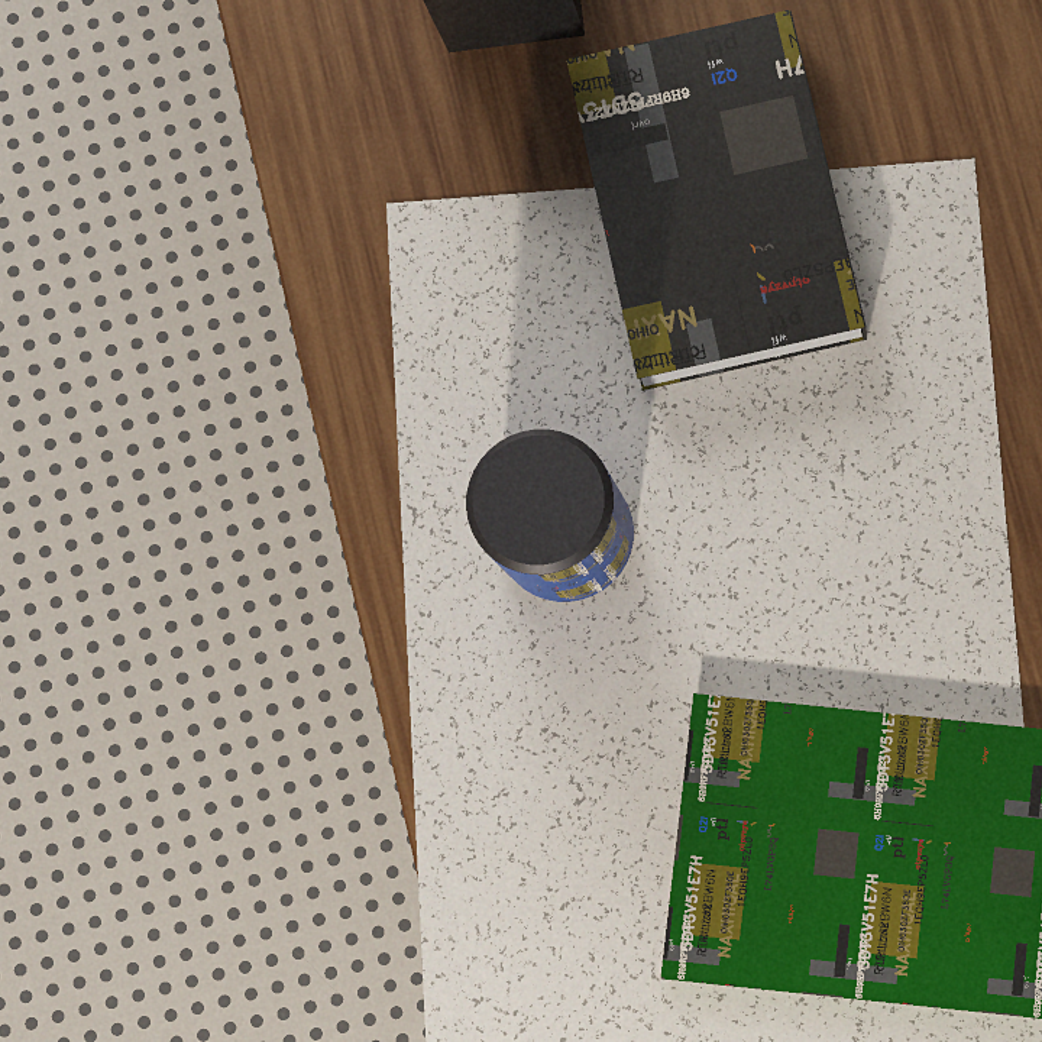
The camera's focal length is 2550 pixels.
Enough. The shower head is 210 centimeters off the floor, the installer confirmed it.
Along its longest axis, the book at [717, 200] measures 19 centimeters.
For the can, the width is 7 centimeters.
